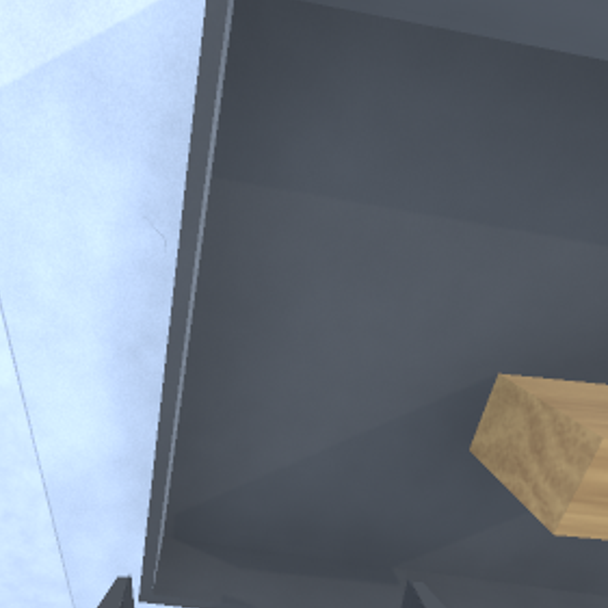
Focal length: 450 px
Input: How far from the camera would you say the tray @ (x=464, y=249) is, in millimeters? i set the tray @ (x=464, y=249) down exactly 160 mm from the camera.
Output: 160 mm.
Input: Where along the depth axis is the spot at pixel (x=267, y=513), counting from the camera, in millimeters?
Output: 167 mm.
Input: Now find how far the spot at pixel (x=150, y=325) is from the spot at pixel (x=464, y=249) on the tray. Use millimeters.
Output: 102 mm.
